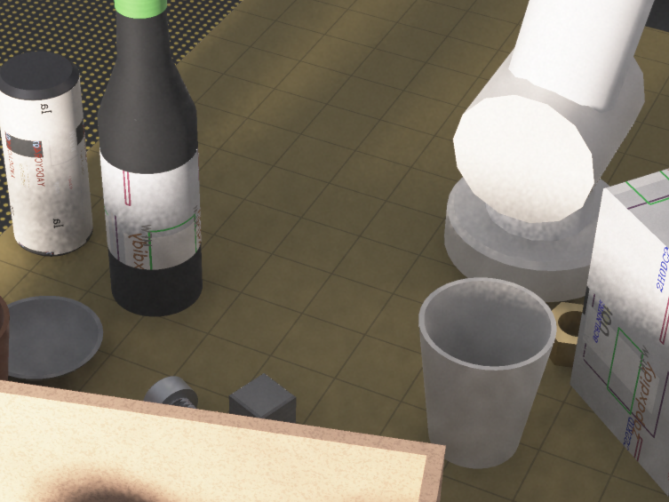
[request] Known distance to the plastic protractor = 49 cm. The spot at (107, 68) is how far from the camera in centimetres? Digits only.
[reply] 248.2
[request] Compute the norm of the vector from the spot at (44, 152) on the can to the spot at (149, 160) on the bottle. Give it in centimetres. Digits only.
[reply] 9.8
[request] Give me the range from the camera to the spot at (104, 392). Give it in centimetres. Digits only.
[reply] 97.2
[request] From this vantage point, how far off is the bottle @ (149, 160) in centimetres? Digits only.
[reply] 94.7
